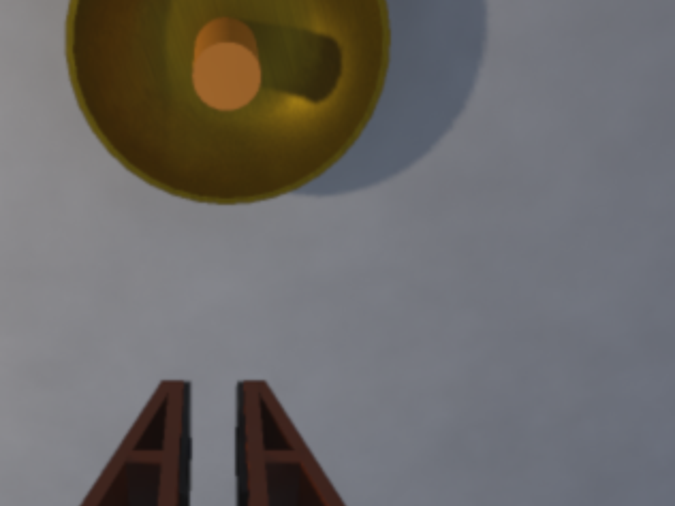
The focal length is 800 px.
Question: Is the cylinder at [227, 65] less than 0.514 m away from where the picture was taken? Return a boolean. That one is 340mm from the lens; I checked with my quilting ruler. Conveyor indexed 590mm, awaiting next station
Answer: True

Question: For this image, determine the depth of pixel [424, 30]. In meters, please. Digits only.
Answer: 0.394

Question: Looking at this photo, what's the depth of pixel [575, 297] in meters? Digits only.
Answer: 0.482

